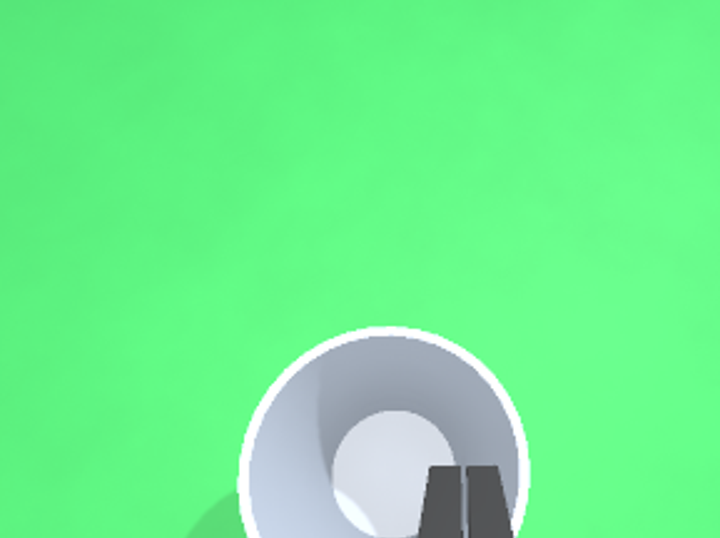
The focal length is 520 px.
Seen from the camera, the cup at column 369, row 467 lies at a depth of 0.23 m.
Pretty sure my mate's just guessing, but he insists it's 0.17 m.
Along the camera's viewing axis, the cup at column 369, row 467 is 0.23 m out.
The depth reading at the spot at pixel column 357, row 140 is 0.3 m.
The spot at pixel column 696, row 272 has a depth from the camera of 0.25 m.
